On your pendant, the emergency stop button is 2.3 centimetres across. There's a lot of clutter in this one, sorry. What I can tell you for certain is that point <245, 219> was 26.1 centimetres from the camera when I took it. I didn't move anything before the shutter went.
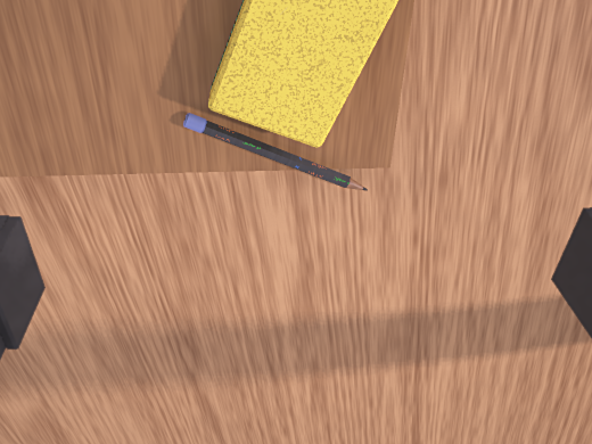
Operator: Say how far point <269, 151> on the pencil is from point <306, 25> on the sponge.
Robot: 6.4 centimetres
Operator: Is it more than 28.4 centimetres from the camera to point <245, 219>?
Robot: no
